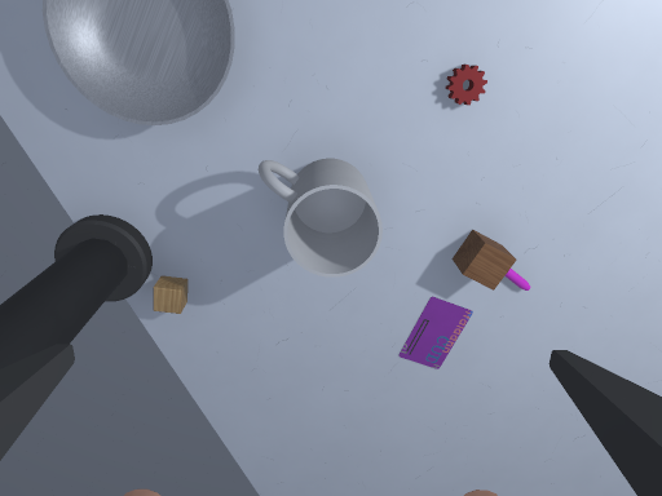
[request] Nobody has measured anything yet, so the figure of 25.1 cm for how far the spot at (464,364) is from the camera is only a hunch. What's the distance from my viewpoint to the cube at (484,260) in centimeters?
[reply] 44.1 cm
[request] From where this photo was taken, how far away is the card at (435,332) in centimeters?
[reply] 51.6 cm
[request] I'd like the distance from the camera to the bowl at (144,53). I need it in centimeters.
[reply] 39.1 cm
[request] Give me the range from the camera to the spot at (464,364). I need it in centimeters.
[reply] 53.7 cm
